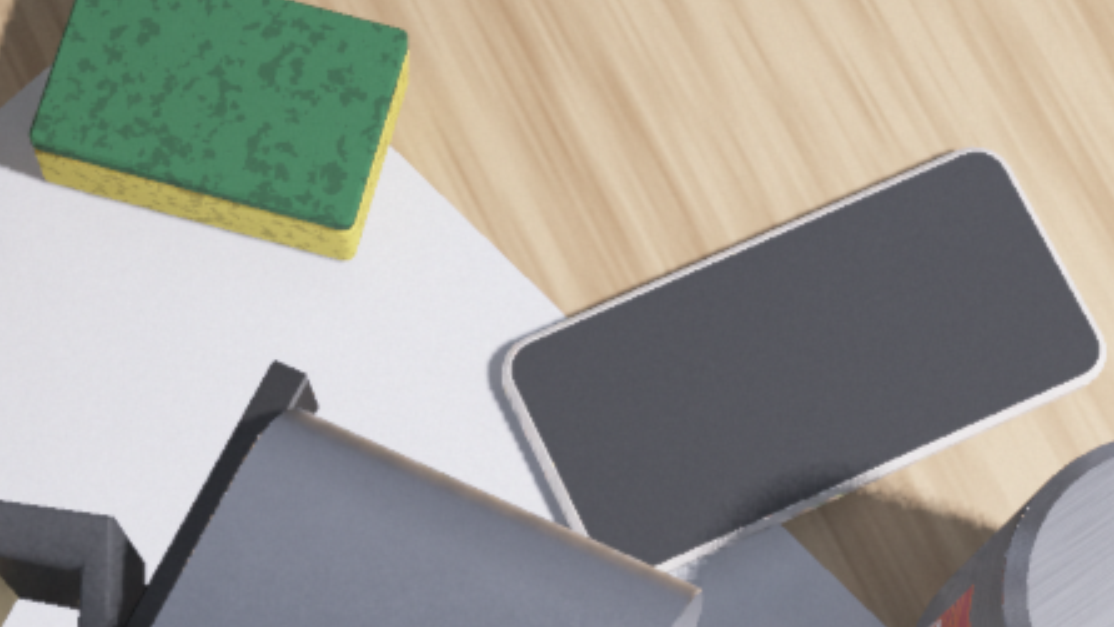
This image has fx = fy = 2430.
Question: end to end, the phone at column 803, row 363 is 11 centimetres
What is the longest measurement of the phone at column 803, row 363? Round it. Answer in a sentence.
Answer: Along its longest axis, the phone at column 803, row 363 measures 11 centimetres.

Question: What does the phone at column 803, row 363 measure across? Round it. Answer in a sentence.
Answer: Measured across, the phone at column 803, row 363 comes to 5 centimetres.

